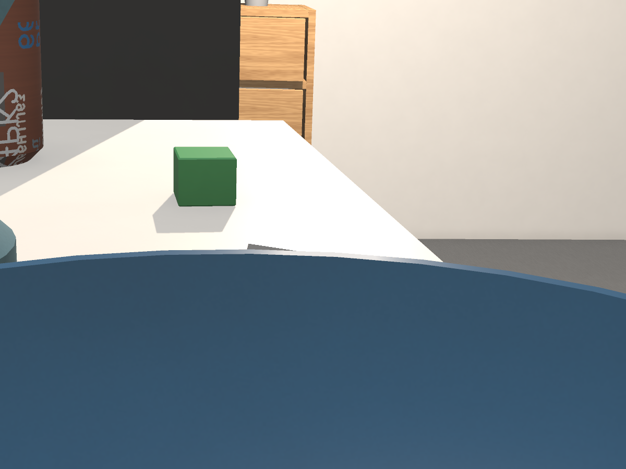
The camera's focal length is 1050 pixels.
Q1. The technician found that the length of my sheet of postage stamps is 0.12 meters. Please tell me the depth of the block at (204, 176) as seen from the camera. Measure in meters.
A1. roughly 0.414 meters

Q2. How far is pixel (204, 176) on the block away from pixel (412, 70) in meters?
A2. roughly 3.106 meters

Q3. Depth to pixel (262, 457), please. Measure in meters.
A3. roughly 0.176 meters

